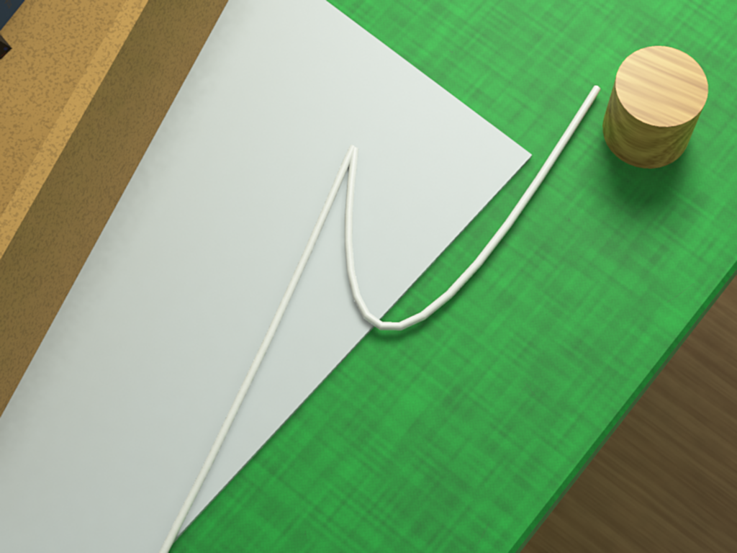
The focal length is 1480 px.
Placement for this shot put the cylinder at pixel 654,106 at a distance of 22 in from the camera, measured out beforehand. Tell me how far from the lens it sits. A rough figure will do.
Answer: 22 in
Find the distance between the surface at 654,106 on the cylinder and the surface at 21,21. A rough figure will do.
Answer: 10 in
